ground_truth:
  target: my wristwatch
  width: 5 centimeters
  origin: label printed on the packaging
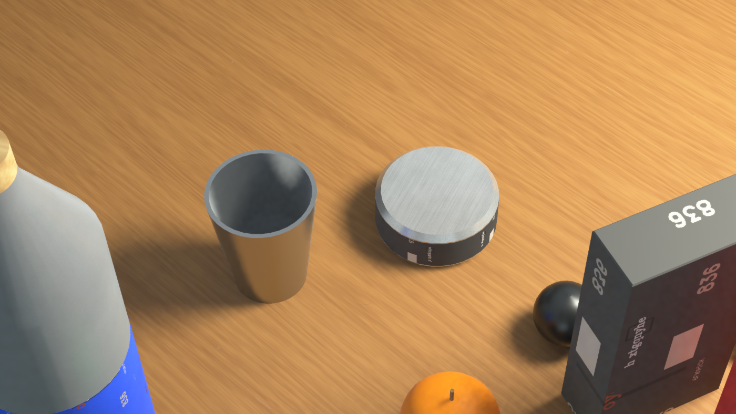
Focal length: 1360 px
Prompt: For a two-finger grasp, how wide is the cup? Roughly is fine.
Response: 7 centimeters

